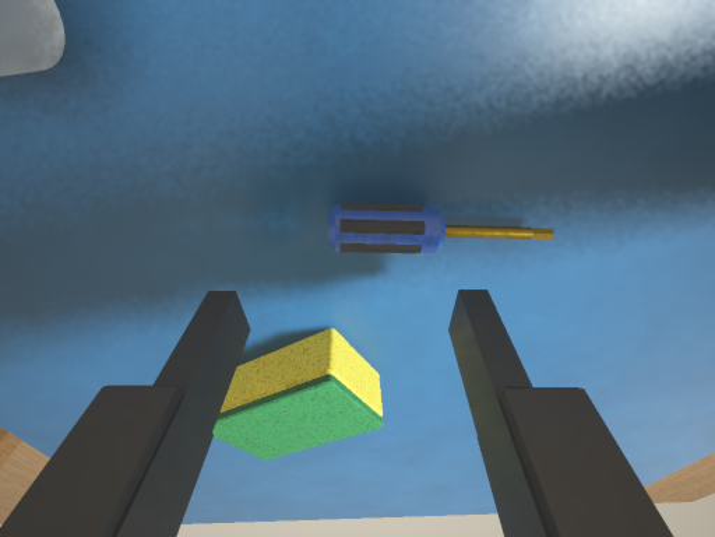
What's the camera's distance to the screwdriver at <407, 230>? about 12 cm
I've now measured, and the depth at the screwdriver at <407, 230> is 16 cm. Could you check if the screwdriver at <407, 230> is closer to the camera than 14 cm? no
